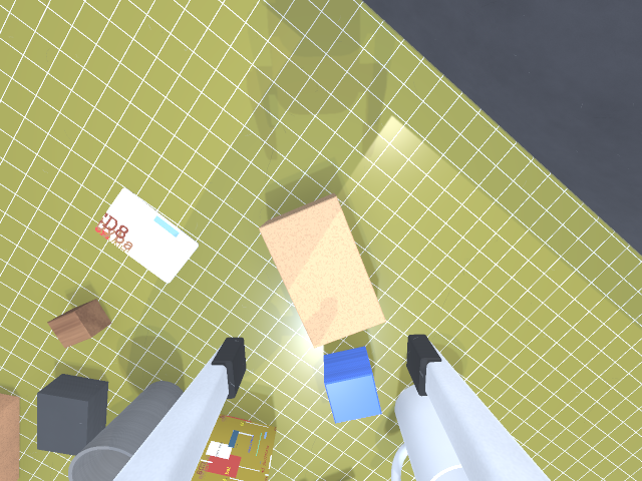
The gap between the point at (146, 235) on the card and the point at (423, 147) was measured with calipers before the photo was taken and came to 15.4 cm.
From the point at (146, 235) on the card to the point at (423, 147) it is 15.4 cm.
